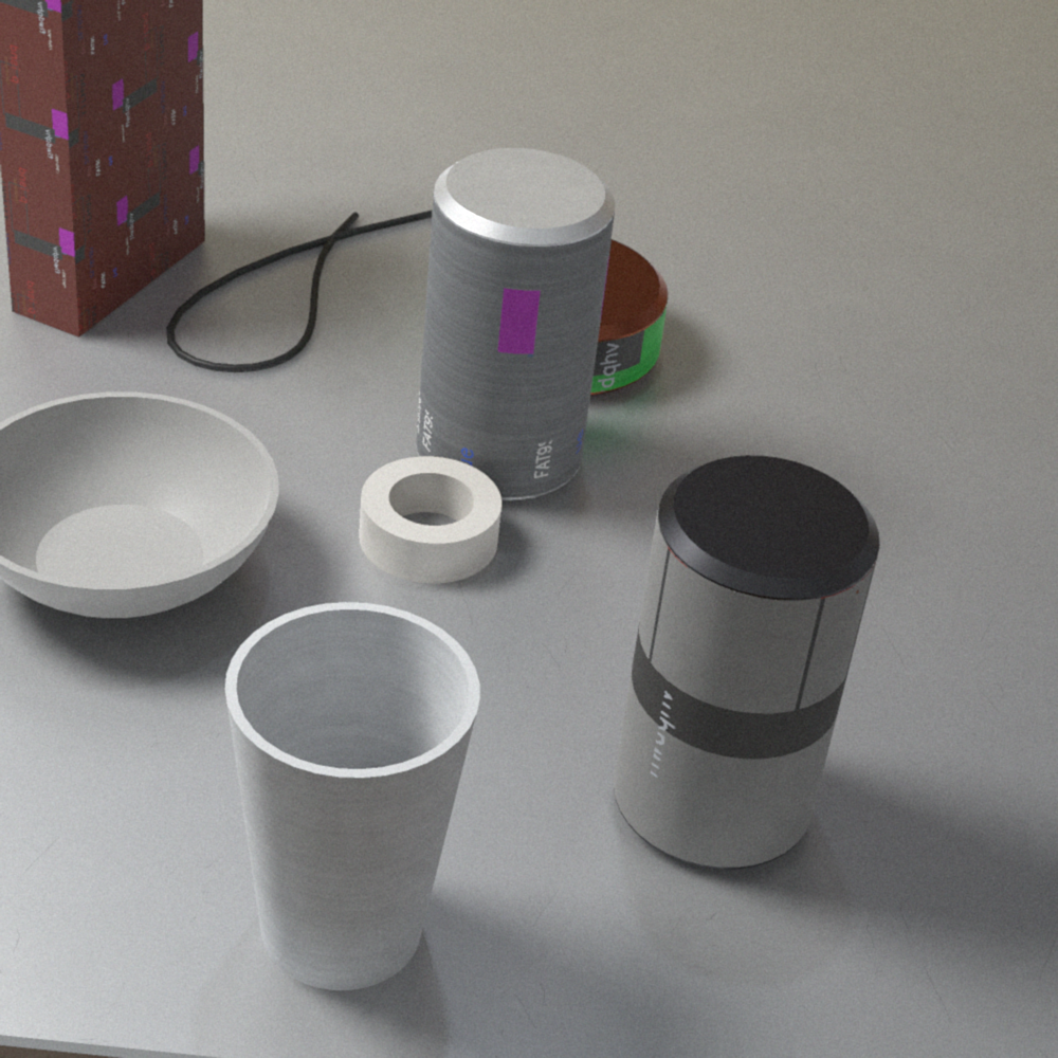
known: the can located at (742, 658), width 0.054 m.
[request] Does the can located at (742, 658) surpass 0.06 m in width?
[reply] no
